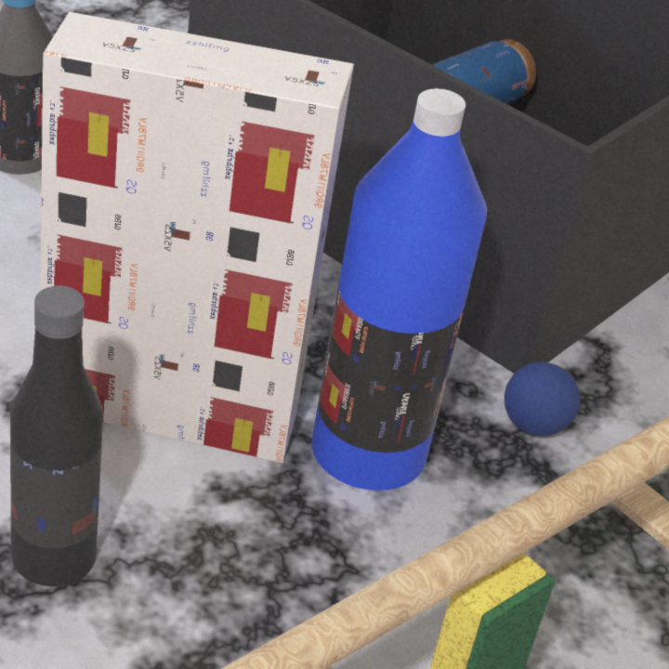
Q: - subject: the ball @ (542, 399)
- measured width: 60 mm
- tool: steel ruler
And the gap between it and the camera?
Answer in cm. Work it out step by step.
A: Physical size ≈ 6.0 cm, as given
Endpoints: (504, 399), (579, 399)
Apparent size = 579 - 504 = 75 px
Focal length ≈ 1550 px
Distance from the camera = focal length * physical size / apparent size = 1550 * 6.0 / 75 = 124.0 cm
